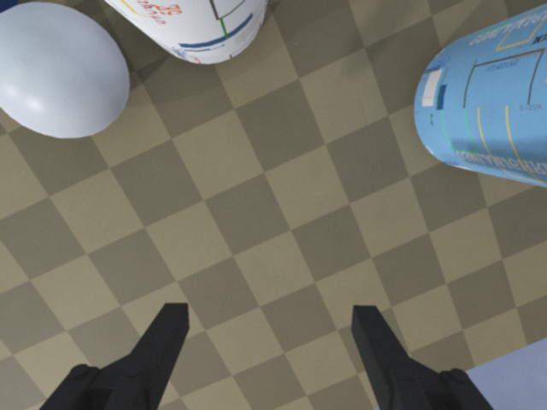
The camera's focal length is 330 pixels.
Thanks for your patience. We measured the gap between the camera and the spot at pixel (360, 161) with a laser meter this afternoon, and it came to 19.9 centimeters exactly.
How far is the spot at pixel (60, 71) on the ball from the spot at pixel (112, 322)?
I get 15.6 centimeters.
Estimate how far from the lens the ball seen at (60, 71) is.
It's 12.9 centimeters away.
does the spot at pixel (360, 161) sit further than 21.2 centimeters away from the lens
No.
